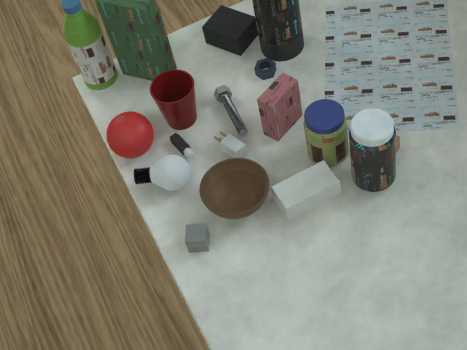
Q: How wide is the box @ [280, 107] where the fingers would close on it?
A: About 0.09 m across.
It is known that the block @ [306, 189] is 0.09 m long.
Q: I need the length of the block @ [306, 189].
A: Based on your figure, 0.09 m.
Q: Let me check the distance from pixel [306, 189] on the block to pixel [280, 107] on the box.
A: Straight line: 0.13 m.
